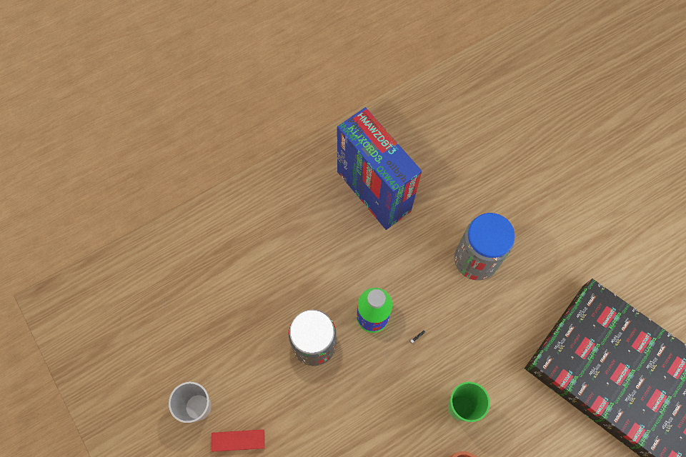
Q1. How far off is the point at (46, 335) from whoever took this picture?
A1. Around 130.7 centimetres.

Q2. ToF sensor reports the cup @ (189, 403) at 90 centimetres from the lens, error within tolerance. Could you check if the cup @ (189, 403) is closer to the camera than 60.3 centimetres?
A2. No.

